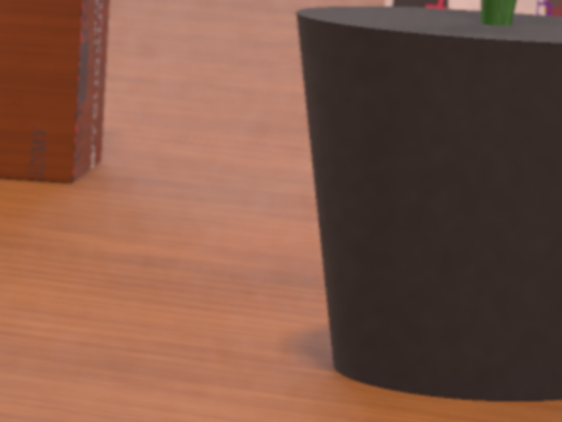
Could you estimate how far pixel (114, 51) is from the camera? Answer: 1564 mm
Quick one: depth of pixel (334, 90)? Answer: 696 mm
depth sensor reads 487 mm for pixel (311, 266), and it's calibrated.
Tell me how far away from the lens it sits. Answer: 487 mm
